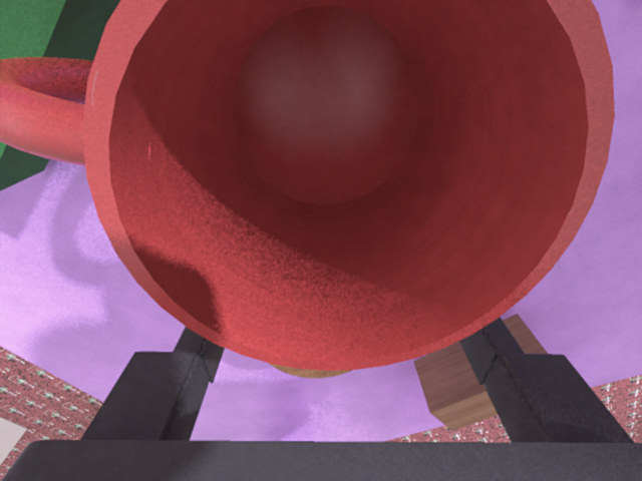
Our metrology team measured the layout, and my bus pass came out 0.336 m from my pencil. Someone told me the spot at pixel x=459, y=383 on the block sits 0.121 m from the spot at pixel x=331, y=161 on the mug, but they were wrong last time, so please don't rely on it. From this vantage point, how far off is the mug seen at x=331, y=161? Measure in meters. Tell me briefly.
0.117 m.
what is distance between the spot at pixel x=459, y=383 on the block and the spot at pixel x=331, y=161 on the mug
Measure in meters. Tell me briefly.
approx 0.145 m
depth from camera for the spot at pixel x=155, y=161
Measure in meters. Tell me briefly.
Somewhere near 0.052 m.
